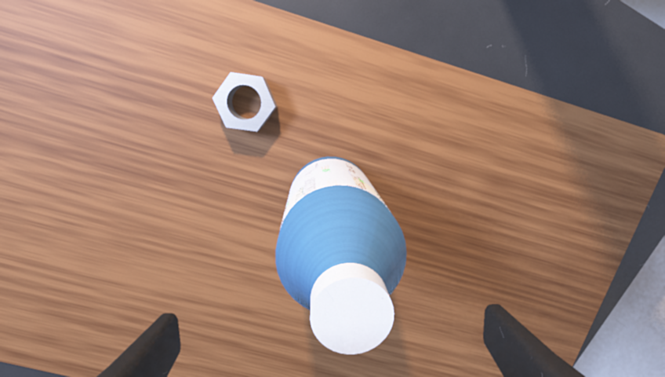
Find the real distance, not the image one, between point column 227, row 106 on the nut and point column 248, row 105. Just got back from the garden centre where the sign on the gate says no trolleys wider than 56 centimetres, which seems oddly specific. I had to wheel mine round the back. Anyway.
2.2 centimetres
